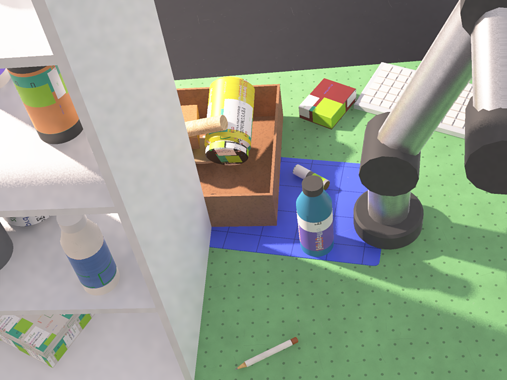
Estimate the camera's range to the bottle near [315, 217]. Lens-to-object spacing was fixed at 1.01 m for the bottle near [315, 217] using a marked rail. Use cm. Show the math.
Depth ≈ 101.0 cm (from the question)
No estimate is needed, so the answer is 101.0 cm.
